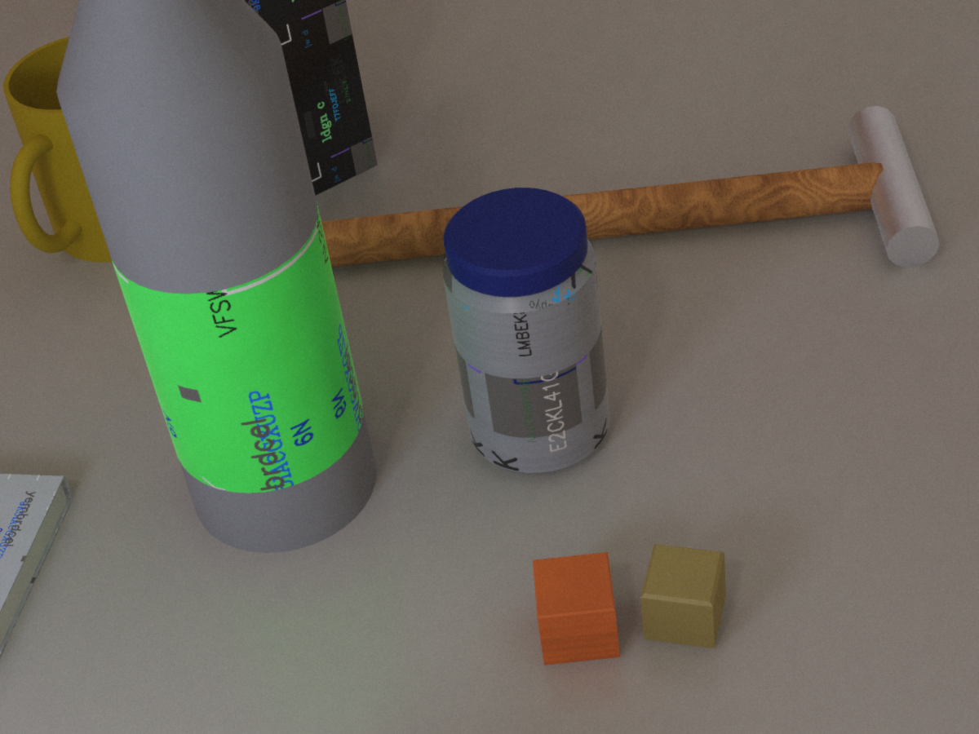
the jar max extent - 5.2 inches
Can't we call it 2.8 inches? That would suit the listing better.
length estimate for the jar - 5.2 inches
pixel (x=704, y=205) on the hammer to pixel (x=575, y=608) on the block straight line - 11.4 inches
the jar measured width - 2.6 inches
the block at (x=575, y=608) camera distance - 27.4 inches
